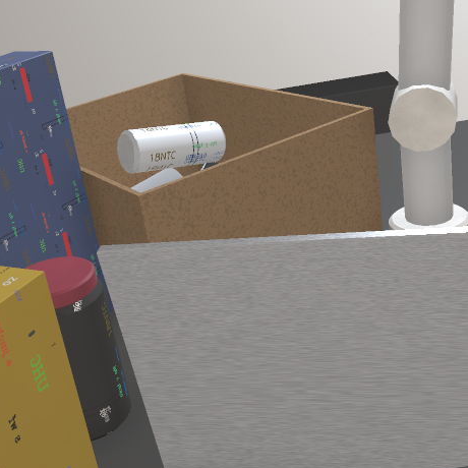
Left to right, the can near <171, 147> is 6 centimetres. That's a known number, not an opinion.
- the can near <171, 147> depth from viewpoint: 119 centimetres
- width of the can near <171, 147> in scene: 6 centimetres
